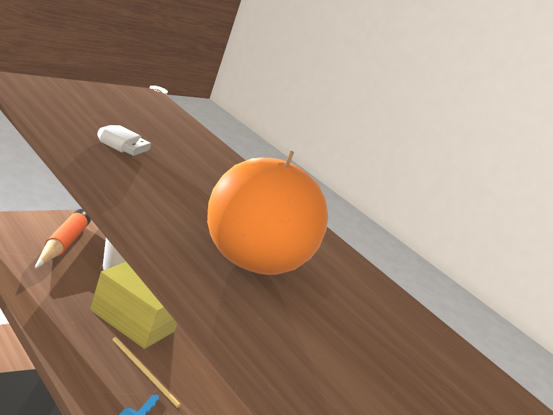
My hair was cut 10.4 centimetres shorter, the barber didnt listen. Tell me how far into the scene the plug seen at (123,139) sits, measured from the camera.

Its depth is about 53.7 centimetres.

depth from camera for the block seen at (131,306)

The depth is 56.7 centimetres.

